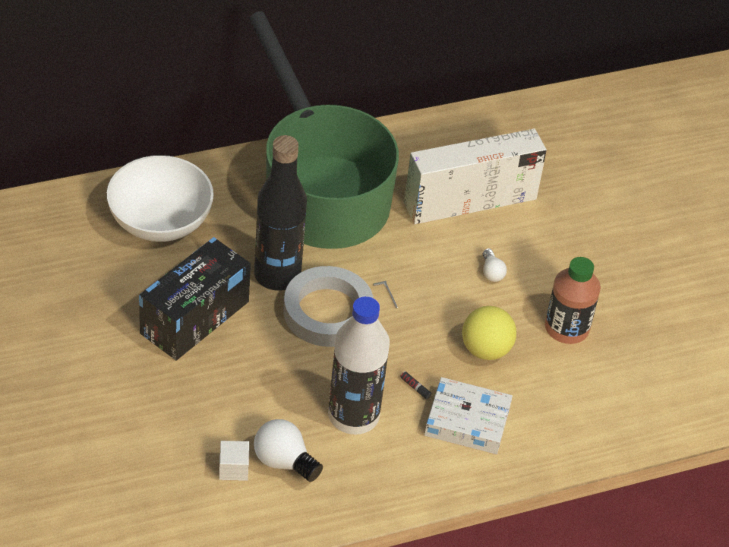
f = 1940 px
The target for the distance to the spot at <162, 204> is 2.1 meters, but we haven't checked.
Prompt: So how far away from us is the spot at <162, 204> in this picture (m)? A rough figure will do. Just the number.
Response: 2.5

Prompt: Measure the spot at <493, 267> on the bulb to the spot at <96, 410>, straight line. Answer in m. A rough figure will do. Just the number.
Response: 0.5

